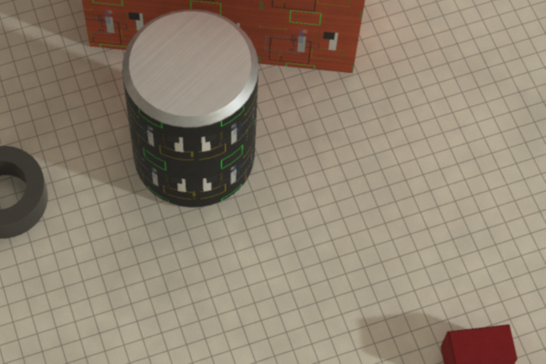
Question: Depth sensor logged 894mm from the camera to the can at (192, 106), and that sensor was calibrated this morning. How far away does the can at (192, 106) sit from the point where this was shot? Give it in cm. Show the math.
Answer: Distance ≈ 89.4 cm (as stated)
No estimate is needed, so the answer is 89.4 cm.
